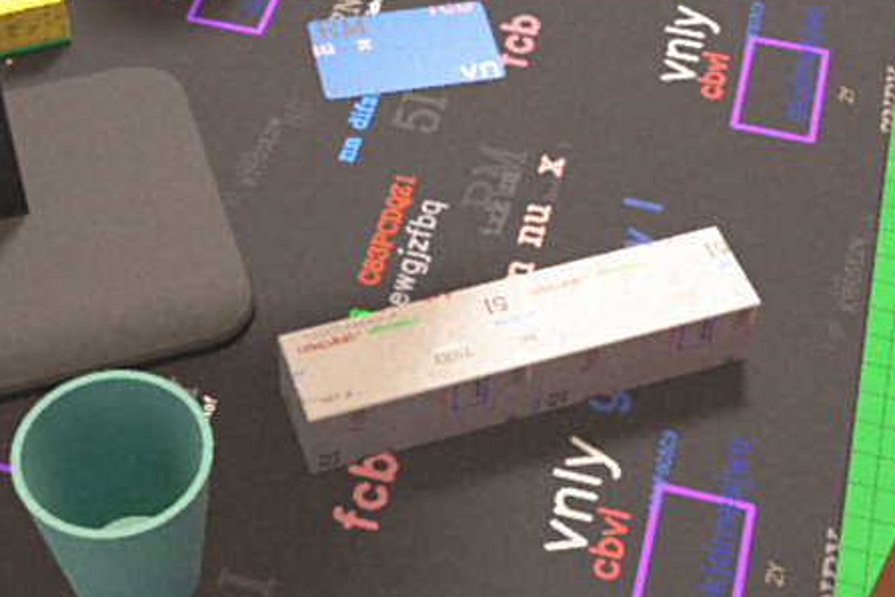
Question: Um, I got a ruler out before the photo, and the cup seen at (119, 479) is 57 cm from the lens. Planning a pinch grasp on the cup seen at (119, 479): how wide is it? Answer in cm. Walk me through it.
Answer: Depth ≈ 57.0 cm, as given
Edge pixels: (47, 539), (211, 446)
Size in pixels = √((211 - 47)² + (539 - 446)²) = 189 px
Focal length ≈ 1700 px
True size = depth · size in pixels / focal length = 57.0 · 189 / 1700 = 6.3 cm
